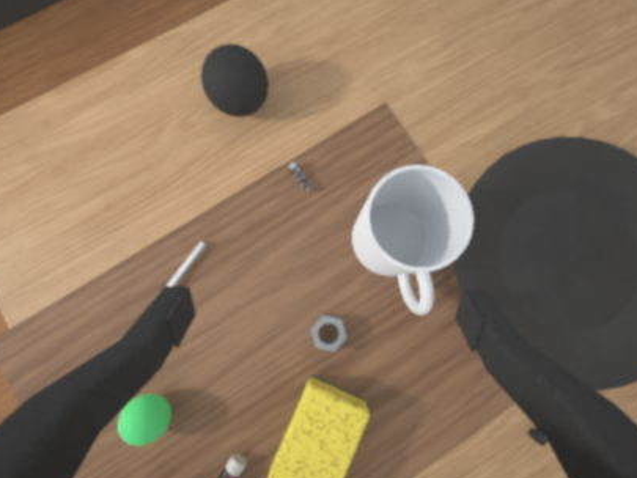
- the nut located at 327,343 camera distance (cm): 31.6
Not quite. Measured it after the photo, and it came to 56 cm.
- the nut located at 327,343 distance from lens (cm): 56
